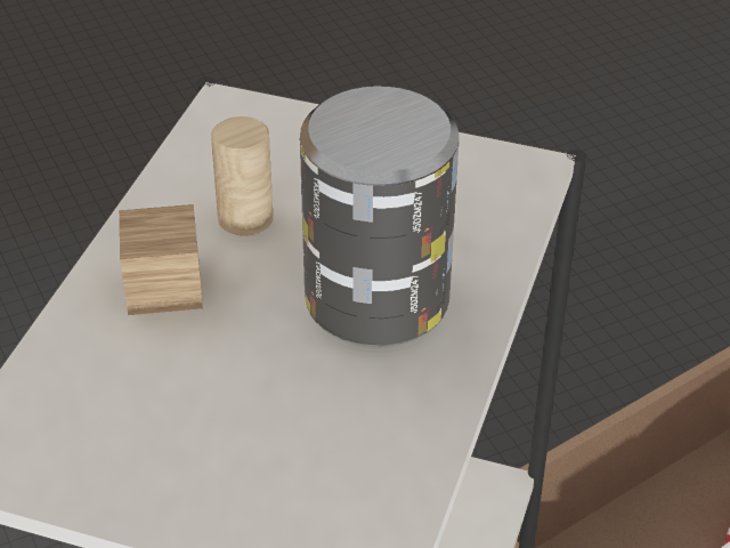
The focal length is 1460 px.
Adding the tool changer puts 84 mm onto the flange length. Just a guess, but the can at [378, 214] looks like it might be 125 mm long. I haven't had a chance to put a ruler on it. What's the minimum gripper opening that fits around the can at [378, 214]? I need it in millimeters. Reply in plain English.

Around 72 mm across.

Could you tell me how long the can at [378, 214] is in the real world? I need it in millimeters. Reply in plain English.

It measures roughly 126 mm.

